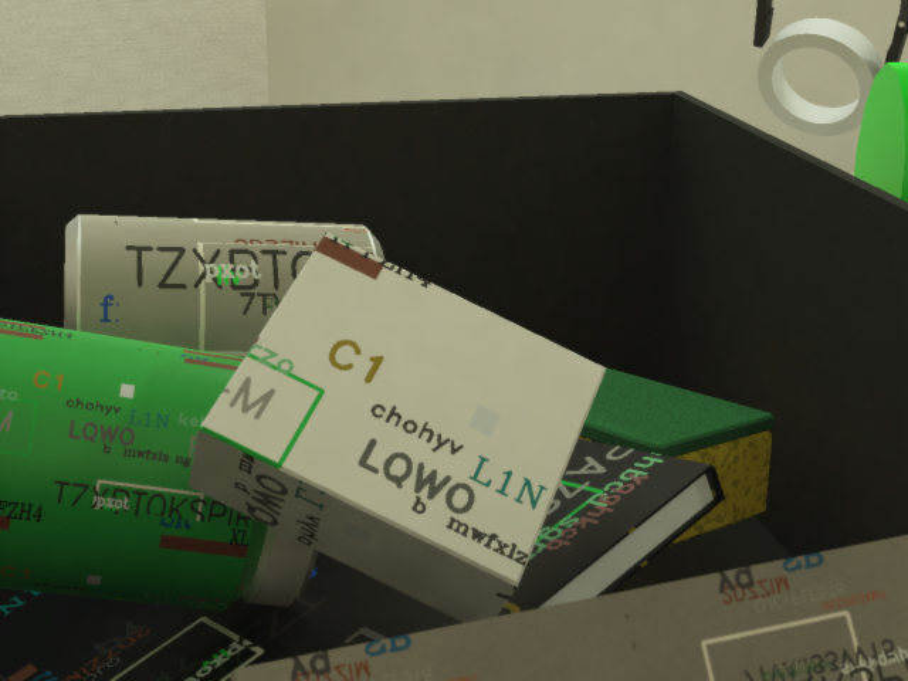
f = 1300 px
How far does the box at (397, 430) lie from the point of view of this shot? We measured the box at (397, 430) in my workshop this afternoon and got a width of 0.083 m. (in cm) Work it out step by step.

Real size ≈ 8.3 cm (your figure)
Edges: (247, 354), (551, 503)
Size in pixels = √((551 − 247)² + (503 − 354)²) = 339 px
Distance from the camera = focal length × real size ÷ size in pixels = 1300 × 8.3 ÷ 339 = 31.8 cm
